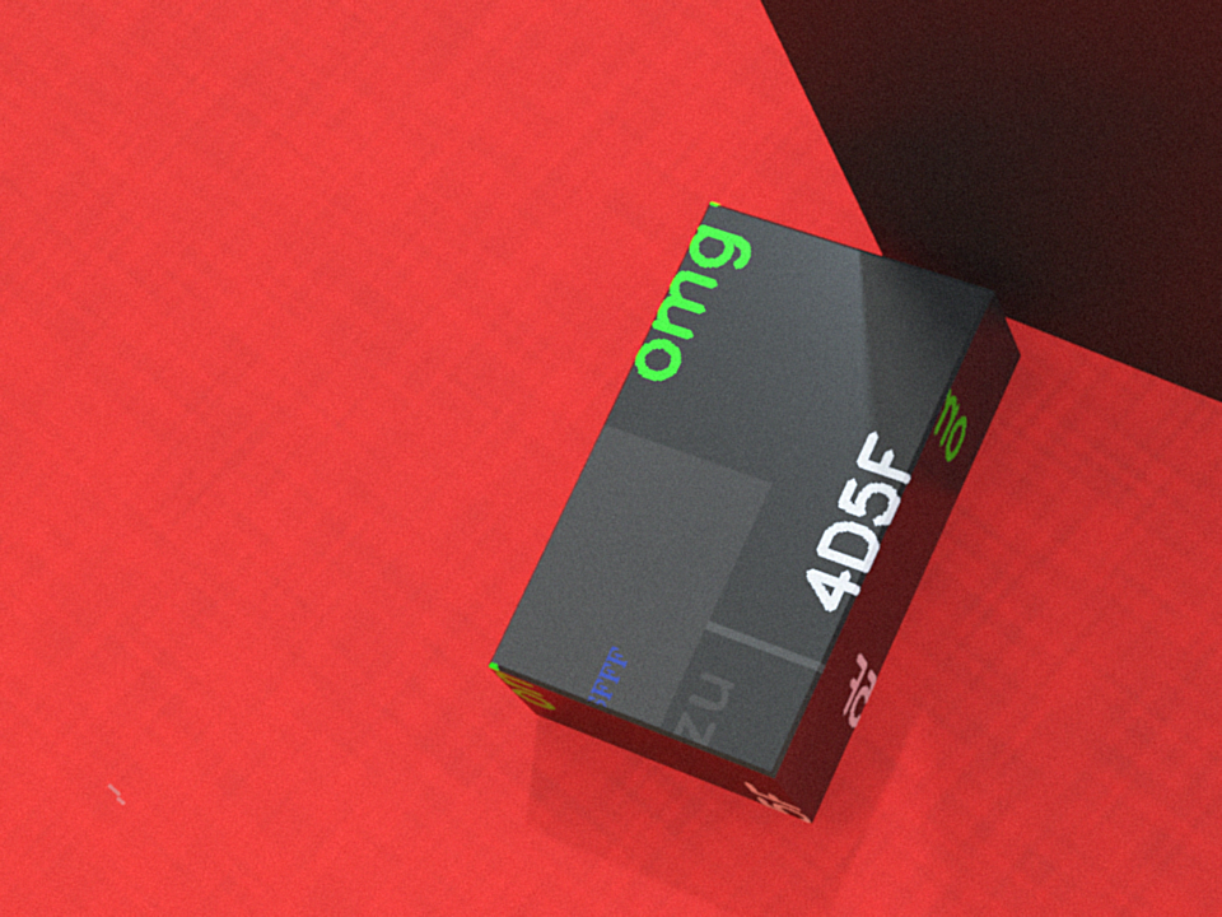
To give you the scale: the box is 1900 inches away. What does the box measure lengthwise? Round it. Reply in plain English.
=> 4 inches, roughly.
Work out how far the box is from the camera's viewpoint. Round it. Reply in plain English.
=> That 1900 inches doesn't fit this picture. I'd estimate 22 inches.
